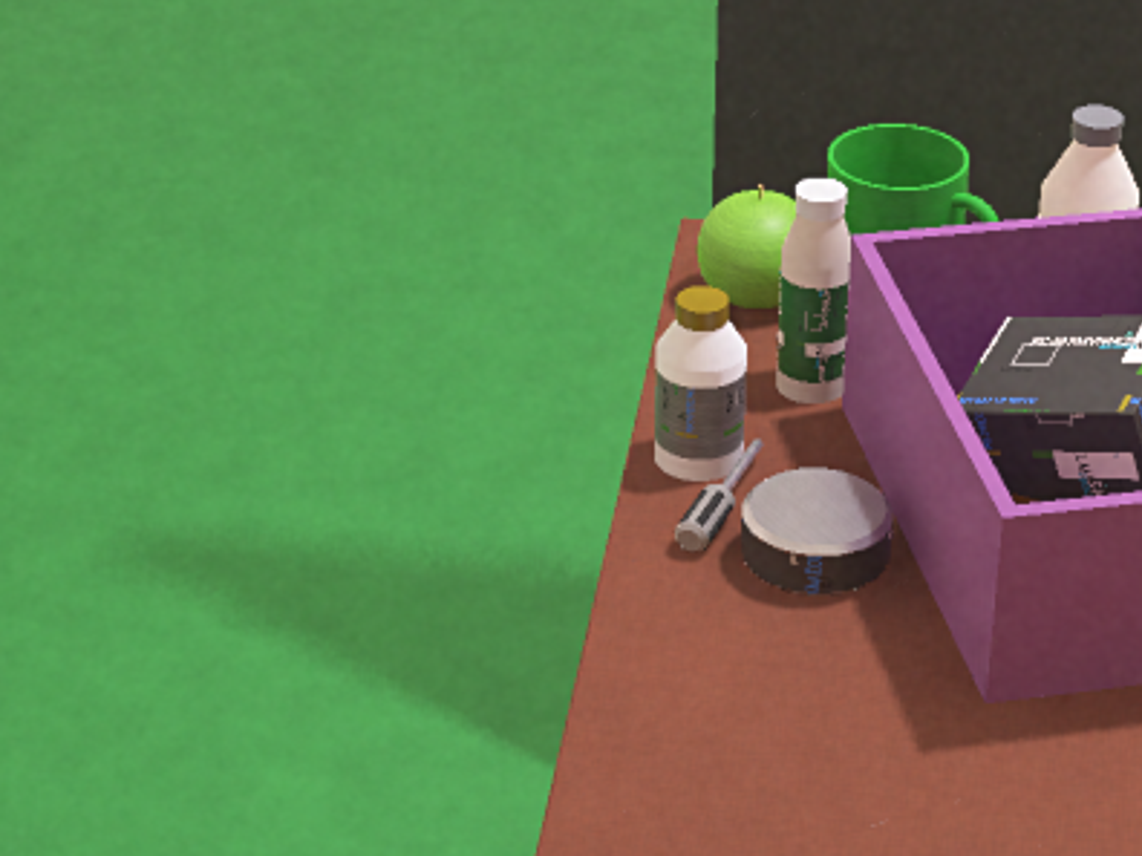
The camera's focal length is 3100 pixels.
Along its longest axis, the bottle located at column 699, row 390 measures 0.12 m.
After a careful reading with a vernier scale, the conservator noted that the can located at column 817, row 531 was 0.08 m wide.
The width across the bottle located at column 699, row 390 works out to 0.05 m.
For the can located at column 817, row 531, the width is 0.08 m.
